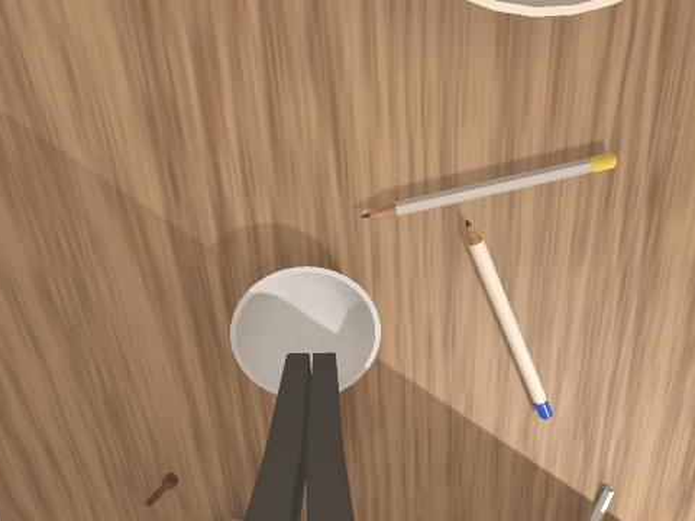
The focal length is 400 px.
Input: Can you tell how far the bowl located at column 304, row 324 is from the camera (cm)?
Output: 23.3
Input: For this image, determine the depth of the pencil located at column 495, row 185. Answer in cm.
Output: 21.1
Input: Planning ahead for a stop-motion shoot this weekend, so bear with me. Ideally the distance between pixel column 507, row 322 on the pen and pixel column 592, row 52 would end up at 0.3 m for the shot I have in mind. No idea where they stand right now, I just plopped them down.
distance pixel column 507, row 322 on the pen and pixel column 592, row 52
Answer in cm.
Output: 14.7
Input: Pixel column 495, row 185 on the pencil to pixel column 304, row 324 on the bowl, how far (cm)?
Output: 12.9
